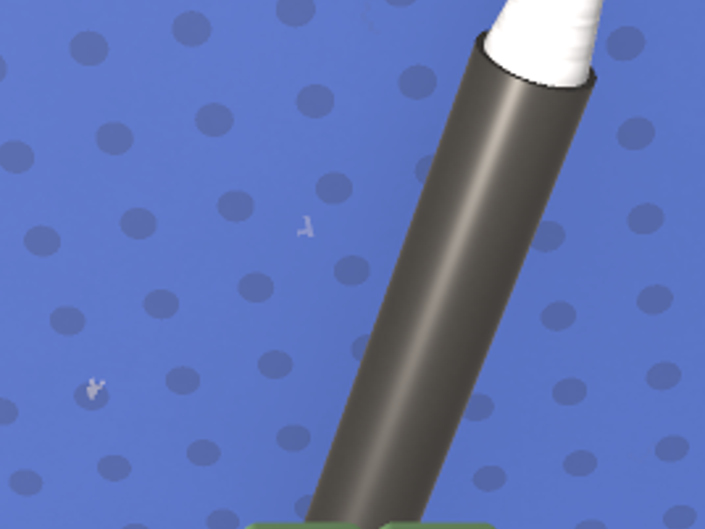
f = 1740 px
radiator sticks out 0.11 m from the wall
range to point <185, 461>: 0.17 m
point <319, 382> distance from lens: 0.16 m
